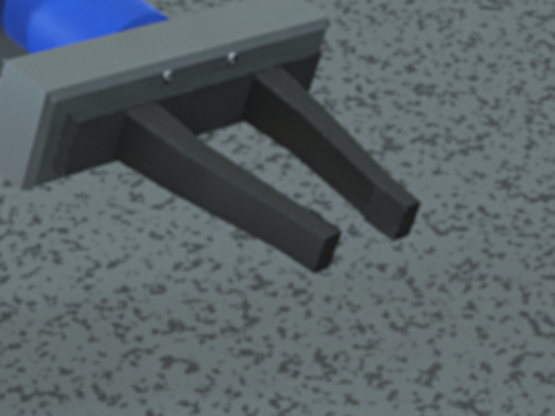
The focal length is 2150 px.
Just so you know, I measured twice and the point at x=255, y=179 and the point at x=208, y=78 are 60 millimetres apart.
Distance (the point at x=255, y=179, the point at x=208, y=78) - 60 millimetres.
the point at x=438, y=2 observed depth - 1459 millimetres.
